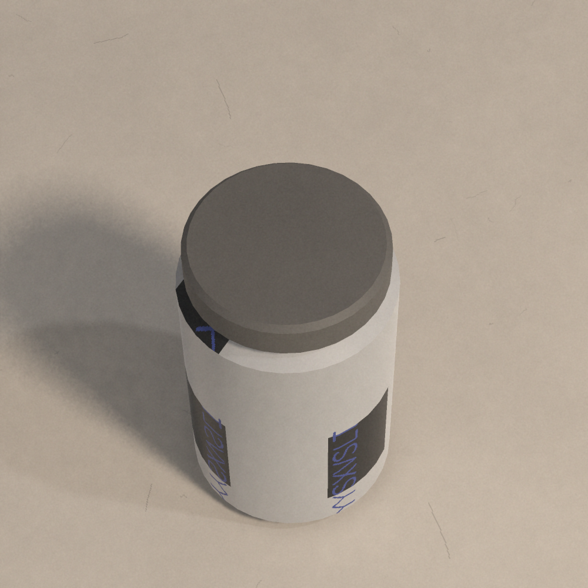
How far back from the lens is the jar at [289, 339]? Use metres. roughly 0.522 meters
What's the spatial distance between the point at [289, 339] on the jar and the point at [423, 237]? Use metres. roughly 0.187 meters
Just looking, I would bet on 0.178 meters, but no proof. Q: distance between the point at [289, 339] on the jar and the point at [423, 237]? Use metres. roughly 0.187 meters
